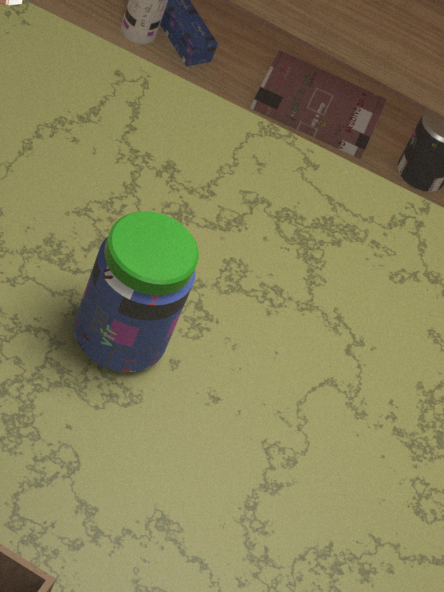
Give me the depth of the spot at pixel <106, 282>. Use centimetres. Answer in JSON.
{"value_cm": 114.8}
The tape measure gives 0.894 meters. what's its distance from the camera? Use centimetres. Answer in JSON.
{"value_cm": 89.4}
